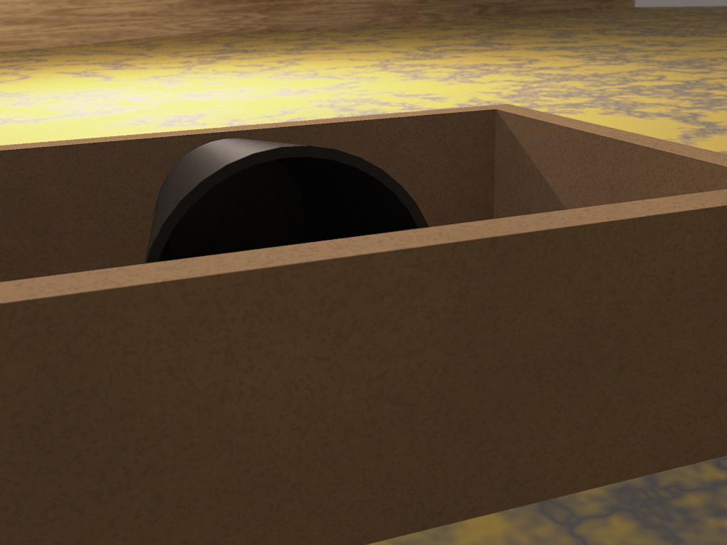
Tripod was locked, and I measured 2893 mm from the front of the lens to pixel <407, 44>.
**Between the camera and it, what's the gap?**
2893 mm

